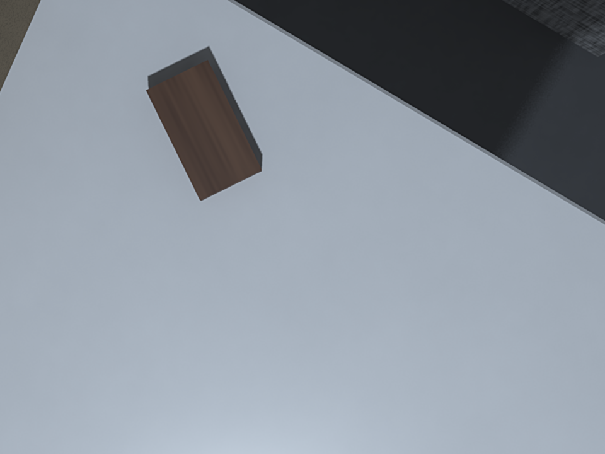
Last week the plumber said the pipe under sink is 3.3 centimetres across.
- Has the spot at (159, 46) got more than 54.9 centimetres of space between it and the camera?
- Yes
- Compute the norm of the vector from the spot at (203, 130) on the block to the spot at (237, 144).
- 1.8 centimetres
